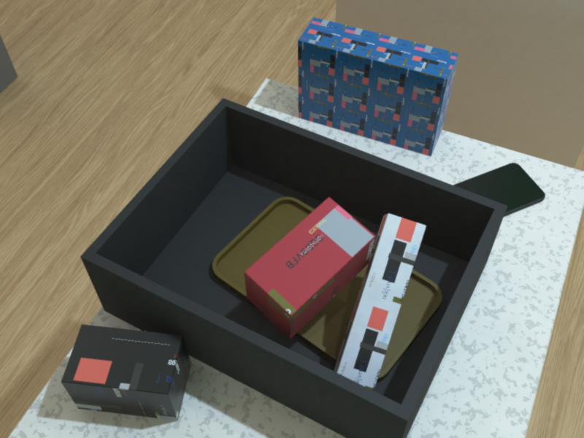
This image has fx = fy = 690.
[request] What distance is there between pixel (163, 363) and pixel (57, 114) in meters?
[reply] about 1.58 m
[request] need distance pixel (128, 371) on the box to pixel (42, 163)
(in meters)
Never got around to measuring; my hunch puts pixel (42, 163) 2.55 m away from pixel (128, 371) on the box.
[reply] about 1.42 m
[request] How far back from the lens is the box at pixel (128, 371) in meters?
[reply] about 0.74 m
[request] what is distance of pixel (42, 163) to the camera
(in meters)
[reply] about 2.01 m
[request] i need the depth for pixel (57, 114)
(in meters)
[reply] about 2.14 m
